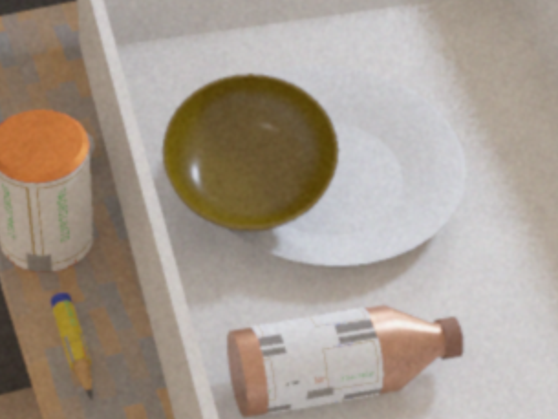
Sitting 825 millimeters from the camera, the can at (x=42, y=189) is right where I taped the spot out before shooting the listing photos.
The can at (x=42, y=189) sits 825 millimeters from the camera.
